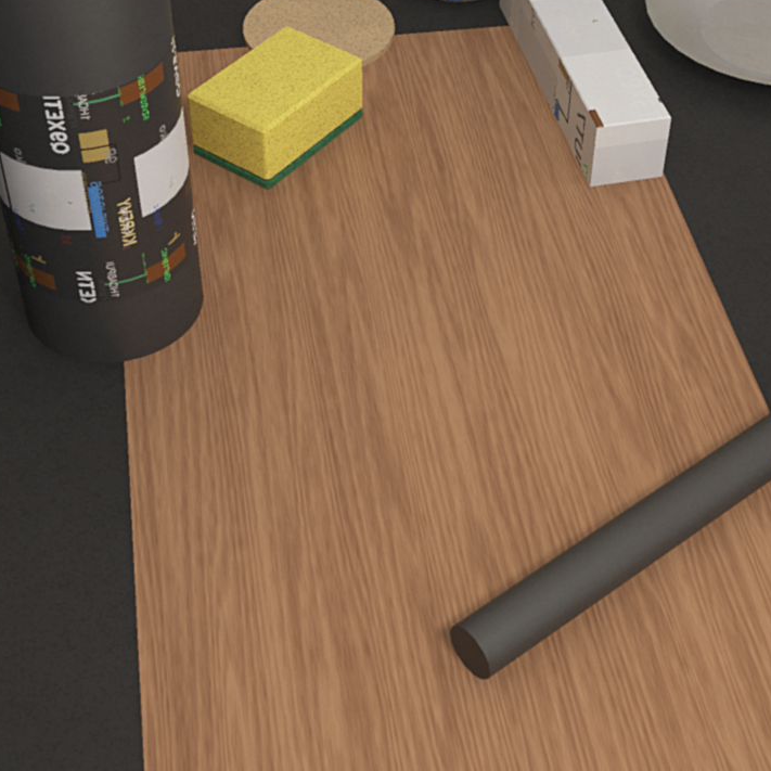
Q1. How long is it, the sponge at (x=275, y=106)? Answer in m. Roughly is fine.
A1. 0.1 meters.

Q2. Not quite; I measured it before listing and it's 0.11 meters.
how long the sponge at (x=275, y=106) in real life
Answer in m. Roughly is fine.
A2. 0.11 meters.

